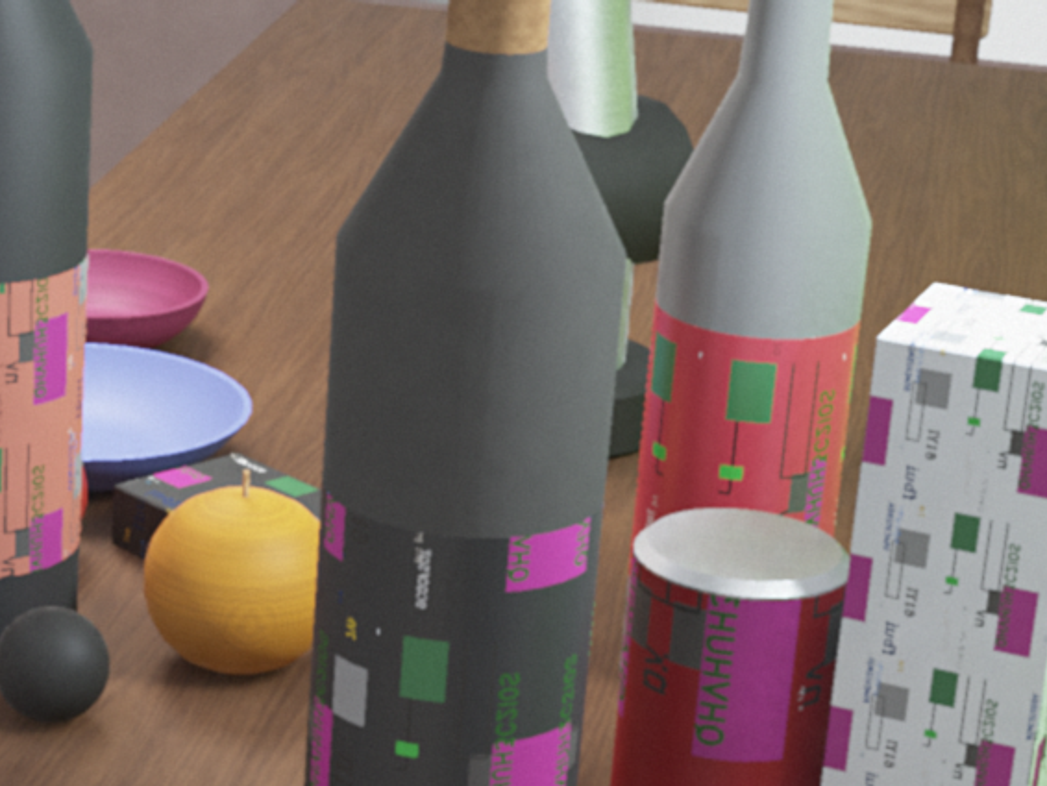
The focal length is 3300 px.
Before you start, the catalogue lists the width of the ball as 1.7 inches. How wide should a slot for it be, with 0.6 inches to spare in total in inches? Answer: 2.3 inches
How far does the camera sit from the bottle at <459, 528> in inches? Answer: 40.3 inches
